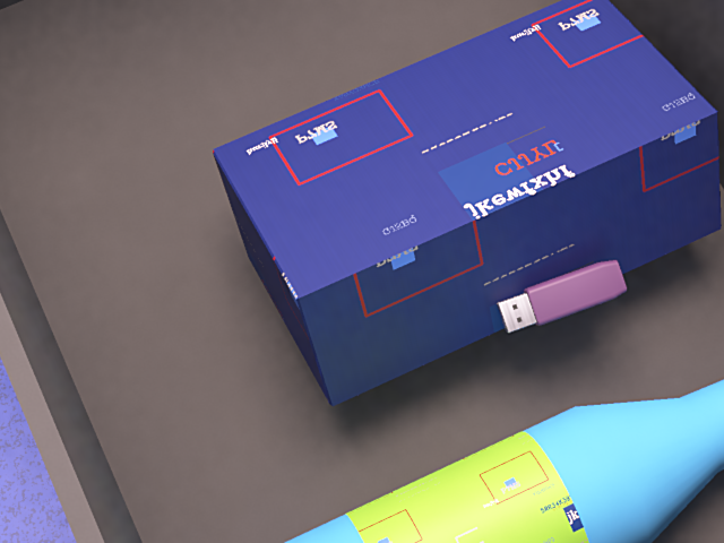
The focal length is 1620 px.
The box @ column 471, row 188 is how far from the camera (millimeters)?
The depth is 606 millimeters.
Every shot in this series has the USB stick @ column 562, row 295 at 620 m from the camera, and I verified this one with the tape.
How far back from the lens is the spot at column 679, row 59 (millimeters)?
About 688 millimeters from the camera.
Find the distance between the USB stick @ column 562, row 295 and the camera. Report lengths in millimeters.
I think there's been a mix-up: it looks like 625 millimeters, not 620 m.
